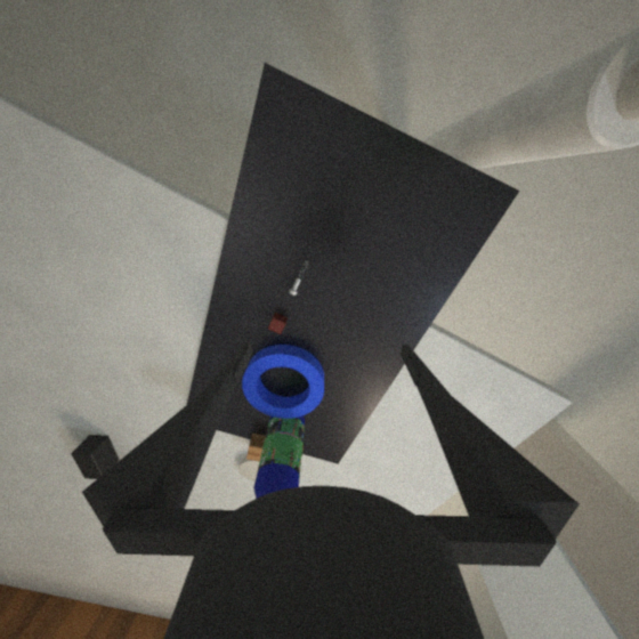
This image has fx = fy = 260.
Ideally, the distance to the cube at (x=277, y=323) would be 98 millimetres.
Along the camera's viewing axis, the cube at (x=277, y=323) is 333 millimetres out.
